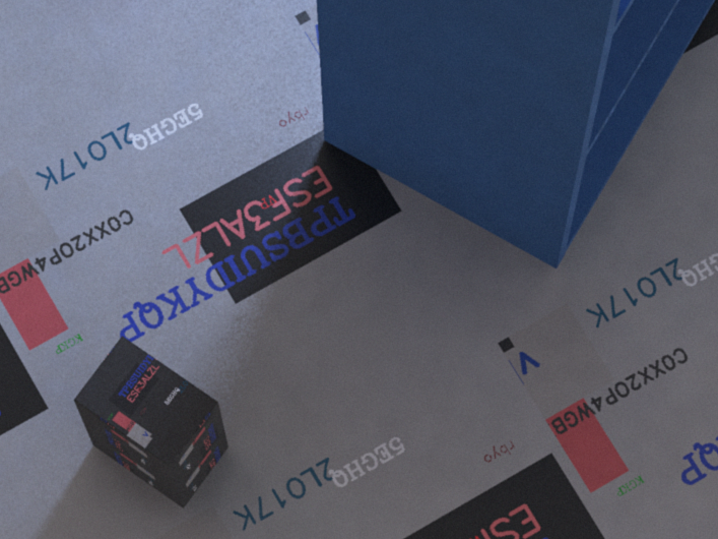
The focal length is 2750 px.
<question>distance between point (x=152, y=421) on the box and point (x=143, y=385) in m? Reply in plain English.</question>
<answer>Straight line: 0.03 metres.</answer>
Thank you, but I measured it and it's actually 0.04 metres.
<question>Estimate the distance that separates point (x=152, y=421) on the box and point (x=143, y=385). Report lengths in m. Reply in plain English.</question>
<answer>It comes to 0.04 metres.</answer>
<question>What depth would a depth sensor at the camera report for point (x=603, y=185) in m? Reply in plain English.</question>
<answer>That's 3.17 metres.</answer>
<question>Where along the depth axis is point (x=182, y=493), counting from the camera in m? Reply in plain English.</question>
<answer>Depth: 3.02 metres.</answer>
